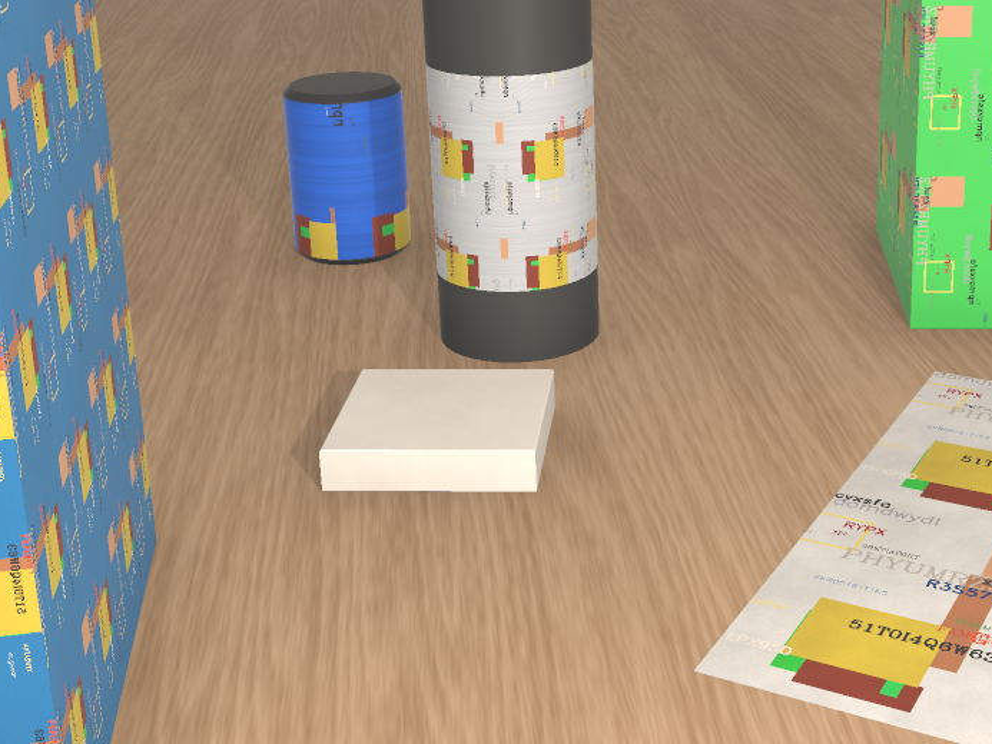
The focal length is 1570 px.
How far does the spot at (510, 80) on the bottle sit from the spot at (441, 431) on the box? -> ~18.5 cm
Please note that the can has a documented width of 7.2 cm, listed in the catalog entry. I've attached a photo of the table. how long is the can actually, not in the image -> ~12.1 cm
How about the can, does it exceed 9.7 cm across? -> no
